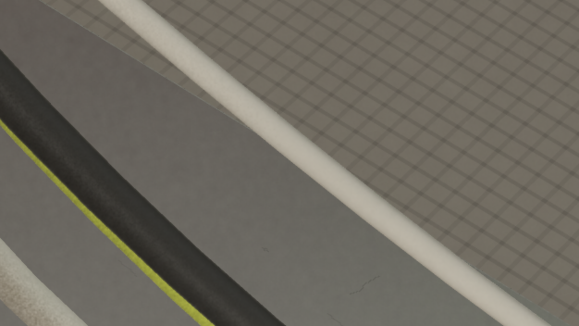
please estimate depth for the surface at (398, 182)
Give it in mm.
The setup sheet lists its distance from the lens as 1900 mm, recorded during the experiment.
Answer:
1900 mm
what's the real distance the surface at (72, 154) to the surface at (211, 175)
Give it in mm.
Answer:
356 mm
